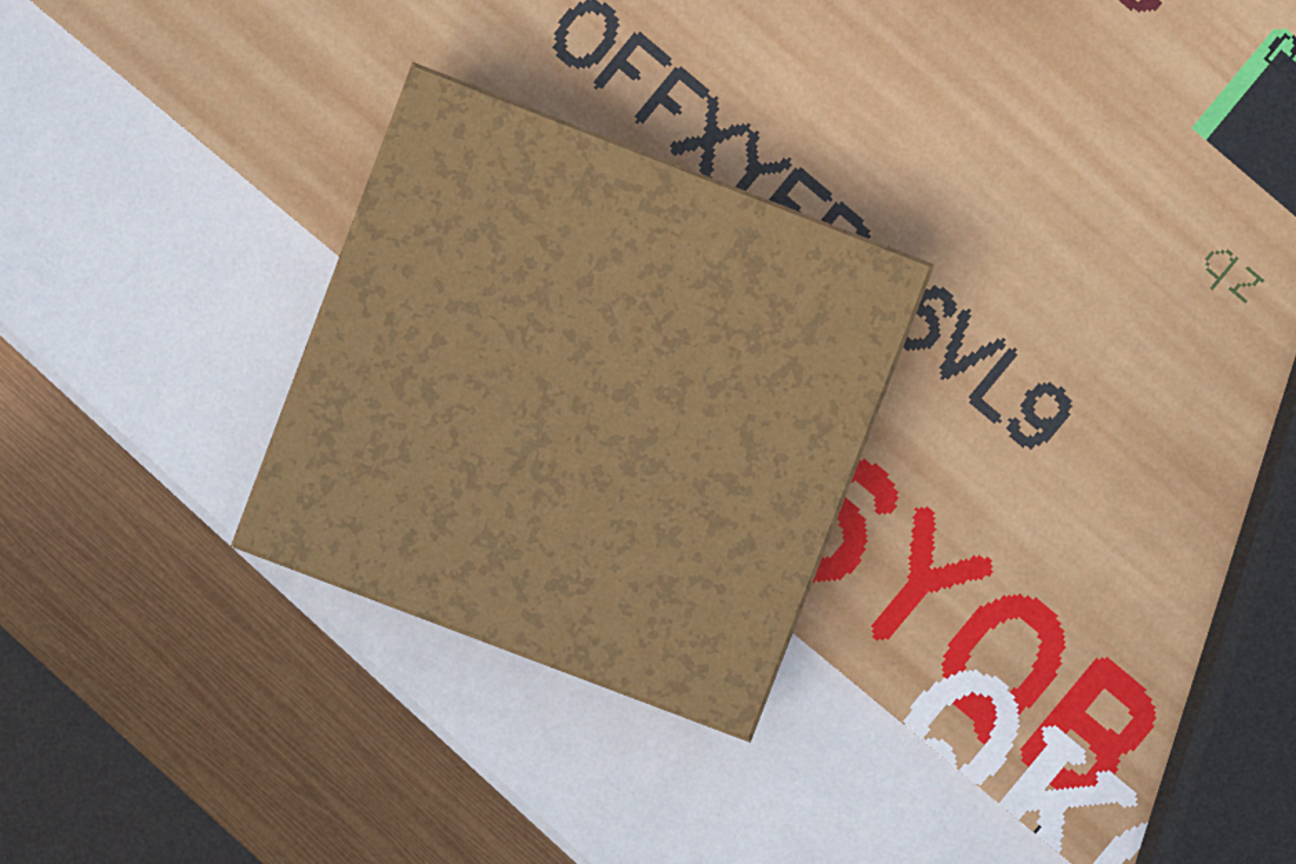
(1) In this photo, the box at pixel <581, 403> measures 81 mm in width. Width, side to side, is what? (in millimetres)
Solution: 81 mm
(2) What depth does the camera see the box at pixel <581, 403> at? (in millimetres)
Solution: 245 mm
